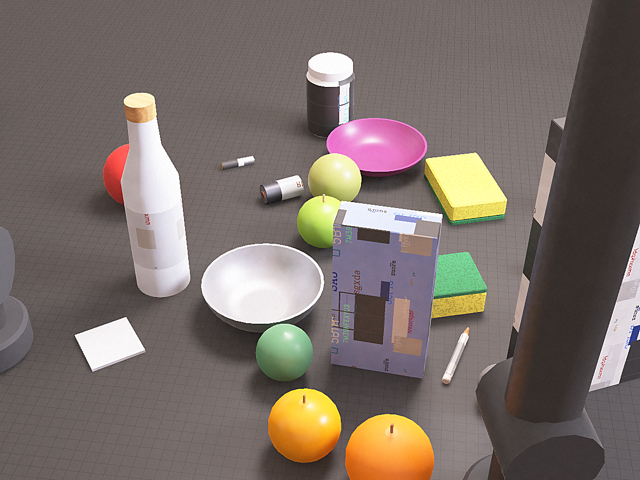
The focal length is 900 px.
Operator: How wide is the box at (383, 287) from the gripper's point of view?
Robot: Looks like 10 cm.
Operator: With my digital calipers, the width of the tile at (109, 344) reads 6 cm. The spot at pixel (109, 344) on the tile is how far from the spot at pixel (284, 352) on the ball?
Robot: 21 cm
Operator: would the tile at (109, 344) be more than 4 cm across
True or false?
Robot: true
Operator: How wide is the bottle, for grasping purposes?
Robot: 6 cm
